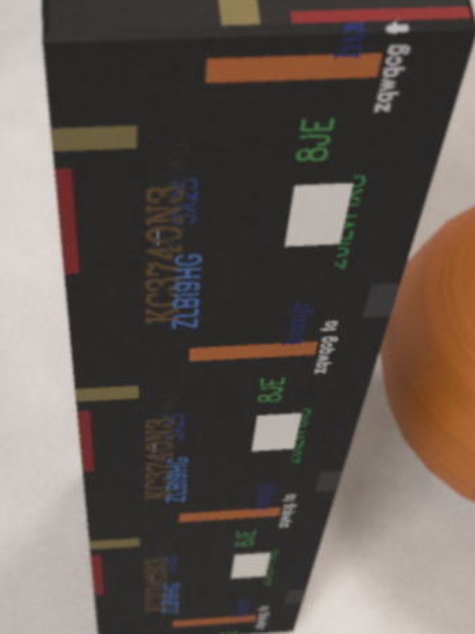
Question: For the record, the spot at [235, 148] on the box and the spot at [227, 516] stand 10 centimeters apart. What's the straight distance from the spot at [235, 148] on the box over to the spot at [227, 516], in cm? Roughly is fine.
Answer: 10

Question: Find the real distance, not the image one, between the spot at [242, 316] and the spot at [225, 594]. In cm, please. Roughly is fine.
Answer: 11

